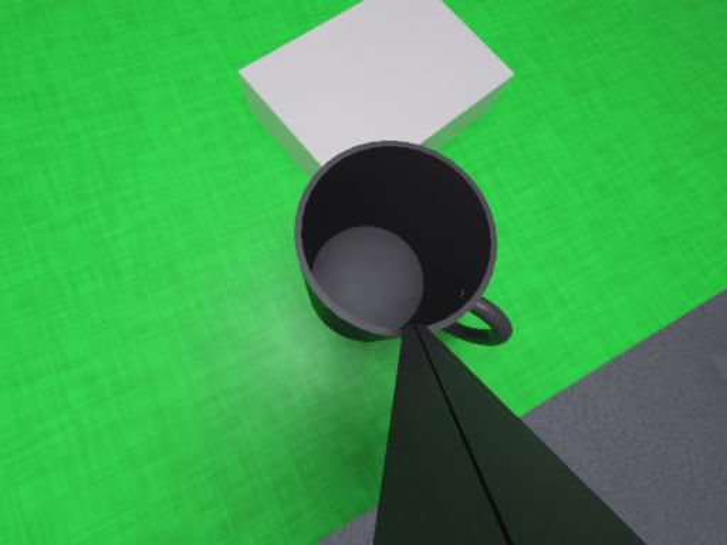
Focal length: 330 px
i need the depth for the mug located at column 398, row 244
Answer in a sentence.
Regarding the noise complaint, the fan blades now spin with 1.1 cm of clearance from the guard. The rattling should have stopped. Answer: Measured from the camera, the mug located at column 398, row 244 is 25.1 cm away.
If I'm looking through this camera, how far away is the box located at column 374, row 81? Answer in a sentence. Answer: Relative to the camera, the box located at column 374, row 81 sits at a depth of 23.9 cm.
